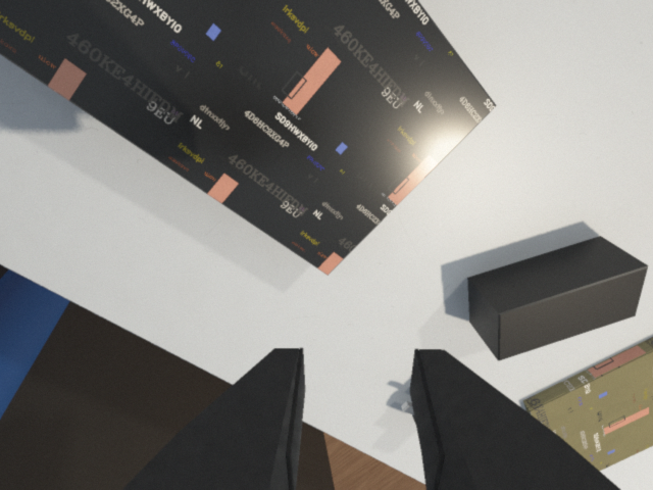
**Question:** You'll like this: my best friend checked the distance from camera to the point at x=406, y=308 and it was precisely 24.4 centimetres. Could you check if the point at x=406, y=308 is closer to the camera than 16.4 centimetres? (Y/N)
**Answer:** N.

